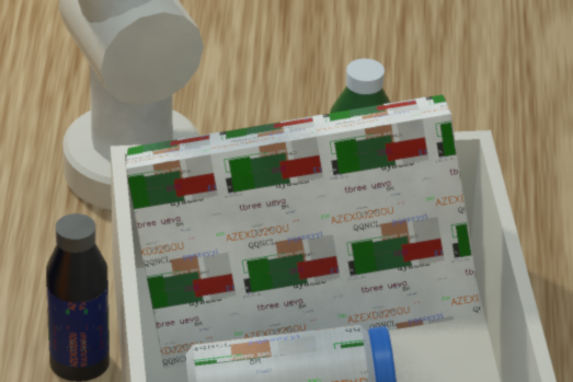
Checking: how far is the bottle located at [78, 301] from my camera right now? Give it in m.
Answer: 2.04 m
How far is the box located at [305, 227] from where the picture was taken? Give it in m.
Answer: 2.01 m
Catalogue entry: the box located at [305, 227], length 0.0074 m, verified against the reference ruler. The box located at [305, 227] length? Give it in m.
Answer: 0.0074 m can't be right. It looks like about 0.24 m.
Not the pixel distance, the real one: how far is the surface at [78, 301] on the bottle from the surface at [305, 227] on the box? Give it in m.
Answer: 0.18 m
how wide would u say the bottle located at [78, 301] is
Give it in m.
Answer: 0.05 m
